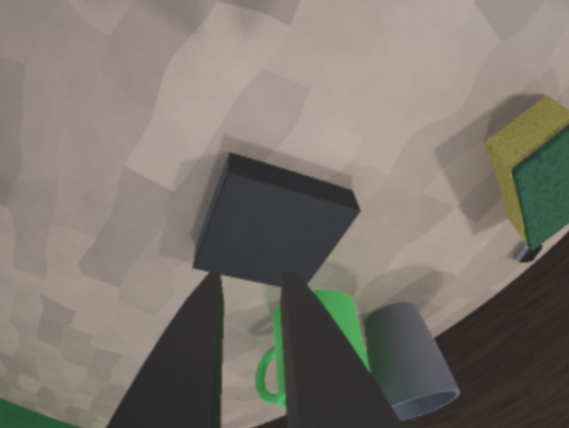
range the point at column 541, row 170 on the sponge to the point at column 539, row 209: 3.7 cm
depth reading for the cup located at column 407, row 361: 25.4 cm
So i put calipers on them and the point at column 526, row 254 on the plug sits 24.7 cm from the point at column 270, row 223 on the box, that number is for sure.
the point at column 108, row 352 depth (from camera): 32.9 cm
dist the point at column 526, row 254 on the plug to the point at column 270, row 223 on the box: 24.7 cm
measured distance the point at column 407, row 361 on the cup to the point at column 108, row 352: 31.4 cm
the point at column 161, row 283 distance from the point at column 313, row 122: 16.9 cm
